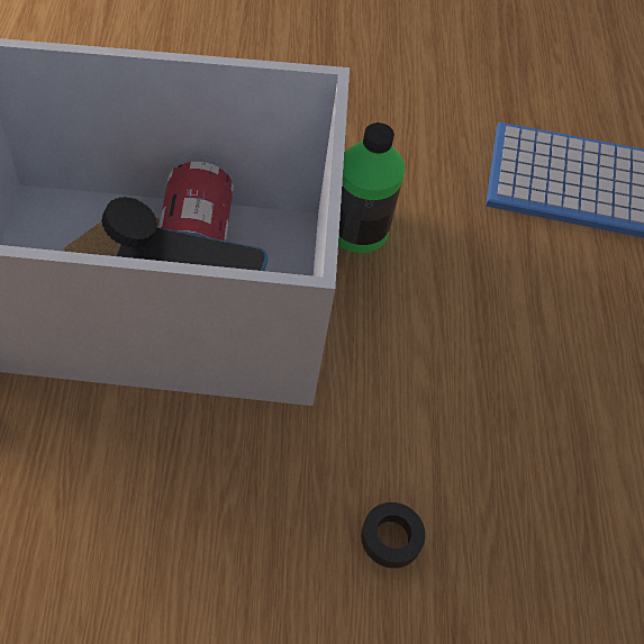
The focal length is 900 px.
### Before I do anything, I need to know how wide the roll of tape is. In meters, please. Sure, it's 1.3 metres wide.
It looks closer to 0.057 metres, so I'd double-check that 1.3 metres.

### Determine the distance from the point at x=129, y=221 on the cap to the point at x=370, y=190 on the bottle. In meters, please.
0.252 metres

